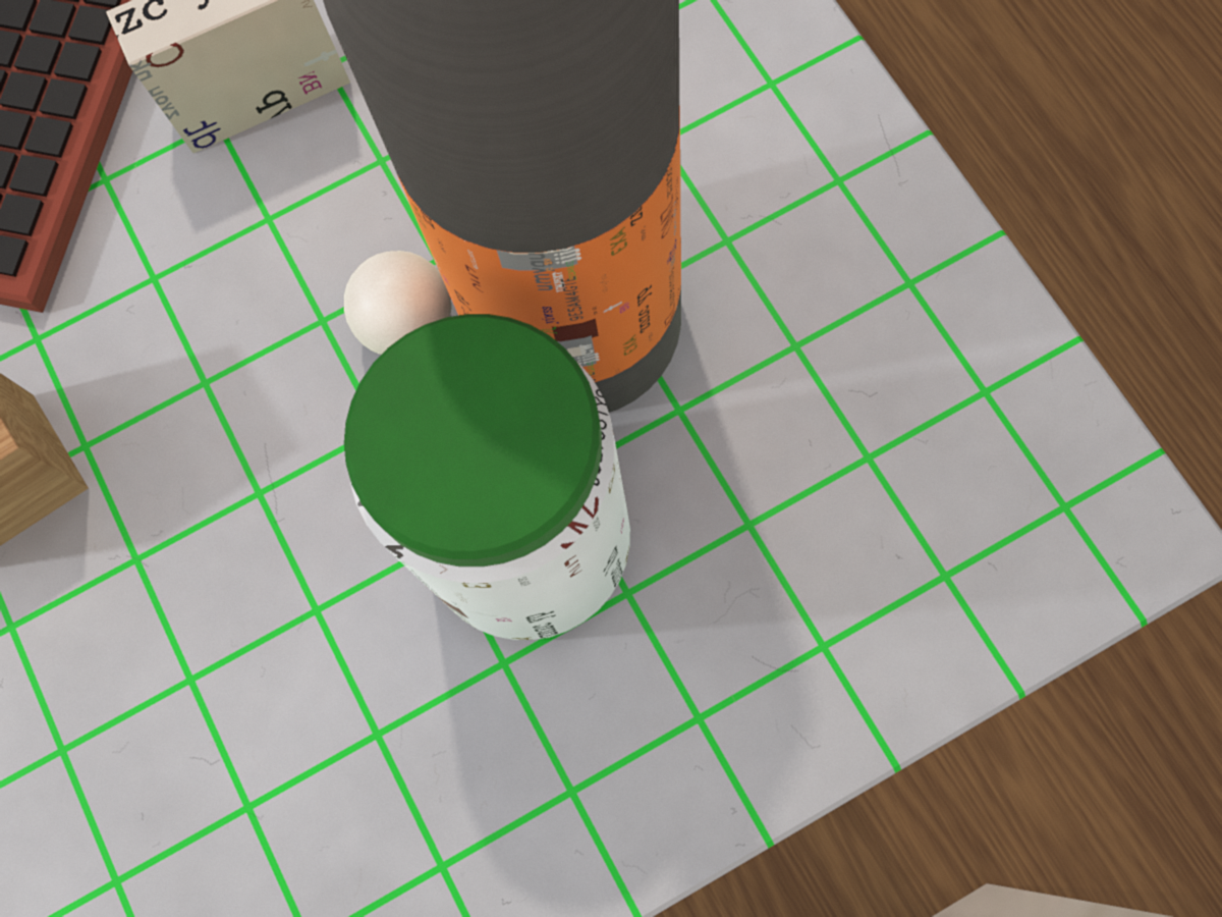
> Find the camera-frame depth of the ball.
490 millimeters
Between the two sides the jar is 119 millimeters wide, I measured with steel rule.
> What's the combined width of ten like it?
1190 millimeters
